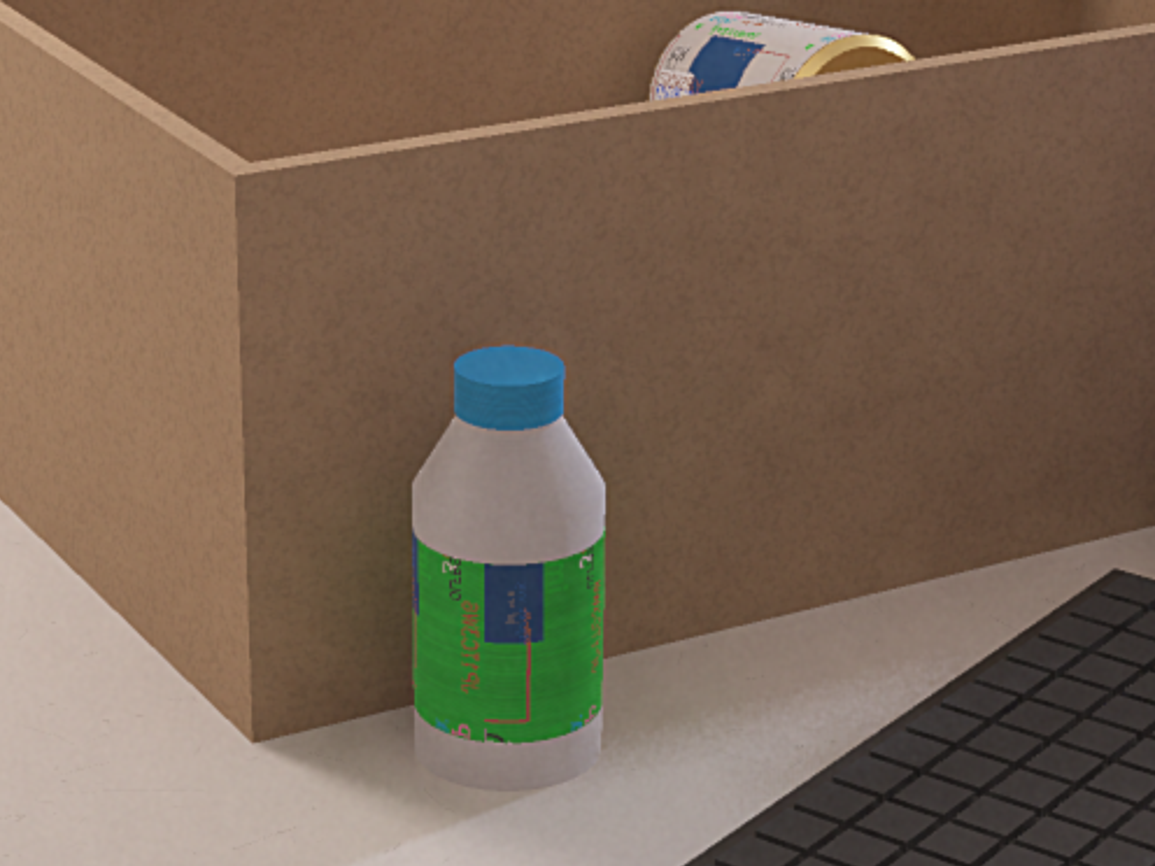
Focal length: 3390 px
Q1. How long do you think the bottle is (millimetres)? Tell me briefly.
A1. The longest visible dimension of the bottle is 124mm.

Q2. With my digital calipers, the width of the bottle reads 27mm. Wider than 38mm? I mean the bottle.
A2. No

